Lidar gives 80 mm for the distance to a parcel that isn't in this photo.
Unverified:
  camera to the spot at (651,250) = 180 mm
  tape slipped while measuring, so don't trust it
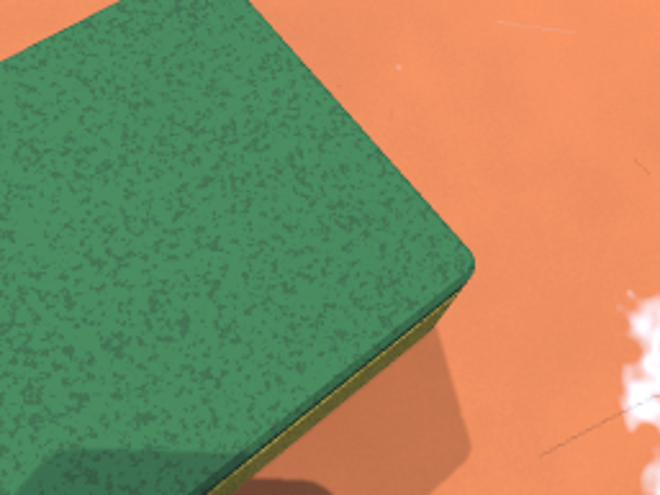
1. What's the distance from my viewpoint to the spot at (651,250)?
roughly 176 mm
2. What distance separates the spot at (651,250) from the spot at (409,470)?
roughly 65 mm
